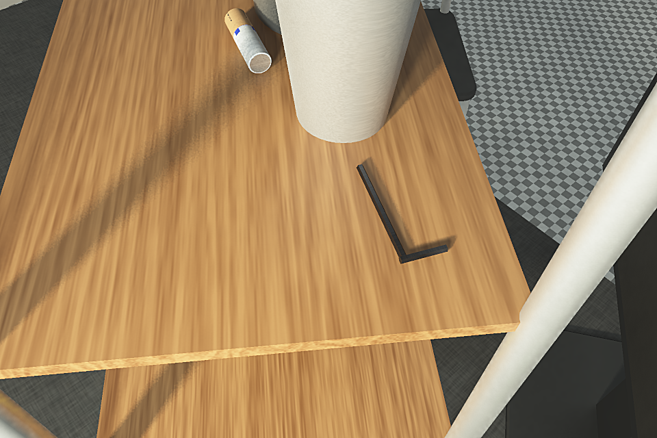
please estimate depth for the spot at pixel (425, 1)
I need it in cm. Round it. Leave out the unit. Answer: 264
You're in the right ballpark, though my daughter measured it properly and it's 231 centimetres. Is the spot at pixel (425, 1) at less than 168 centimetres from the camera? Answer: no
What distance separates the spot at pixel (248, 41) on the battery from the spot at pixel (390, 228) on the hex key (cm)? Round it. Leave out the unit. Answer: 13
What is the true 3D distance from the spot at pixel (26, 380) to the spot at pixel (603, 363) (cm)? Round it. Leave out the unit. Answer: 55
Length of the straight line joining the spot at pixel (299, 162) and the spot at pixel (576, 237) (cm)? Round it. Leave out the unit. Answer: 13
